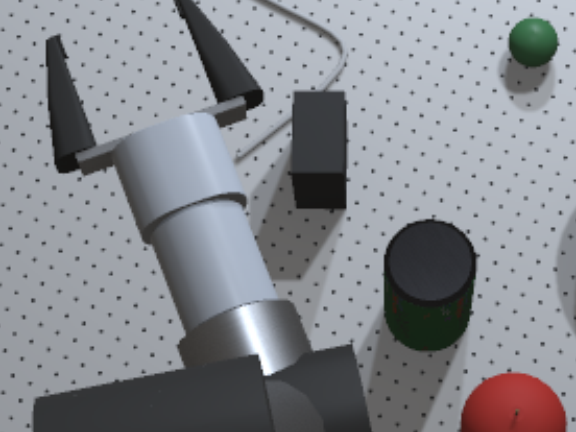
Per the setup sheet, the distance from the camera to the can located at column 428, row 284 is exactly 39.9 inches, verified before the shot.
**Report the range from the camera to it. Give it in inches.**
39.9

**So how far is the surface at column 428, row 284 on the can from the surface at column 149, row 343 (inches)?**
7.8

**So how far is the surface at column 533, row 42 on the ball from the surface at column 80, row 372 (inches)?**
13.8

